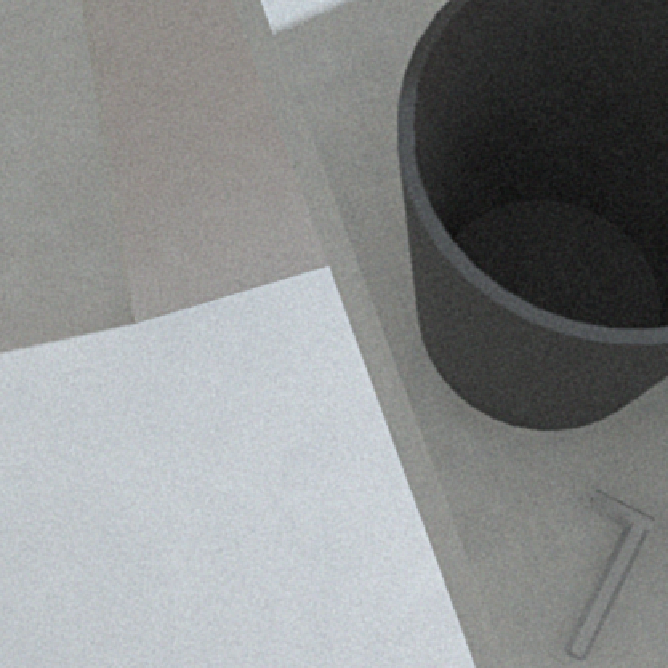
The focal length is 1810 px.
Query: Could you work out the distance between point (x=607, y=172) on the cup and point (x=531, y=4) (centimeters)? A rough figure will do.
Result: 7 centimeters.
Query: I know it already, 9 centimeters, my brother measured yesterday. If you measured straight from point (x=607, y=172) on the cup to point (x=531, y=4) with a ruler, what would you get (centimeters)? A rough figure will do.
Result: 9 centimeters.
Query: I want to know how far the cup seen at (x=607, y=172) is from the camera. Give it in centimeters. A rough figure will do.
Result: 59 centimeters.
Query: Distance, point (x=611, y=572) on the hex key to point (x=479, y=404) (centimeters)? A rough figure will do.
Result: 7 centimeters.
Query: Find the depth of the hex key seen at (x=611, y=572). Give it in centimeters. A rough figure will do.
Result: 57 centimeters.
